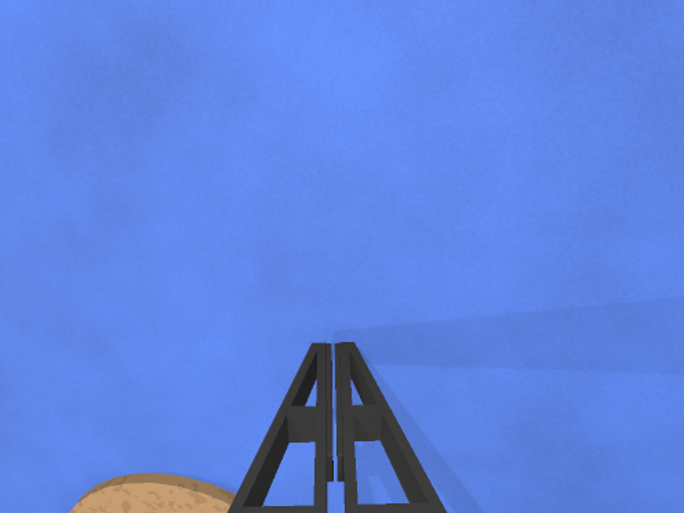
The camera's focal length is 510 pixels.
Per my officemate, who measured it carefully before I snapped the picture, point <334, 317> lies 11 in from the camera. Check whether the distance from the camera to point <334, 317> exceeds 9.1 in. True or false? true
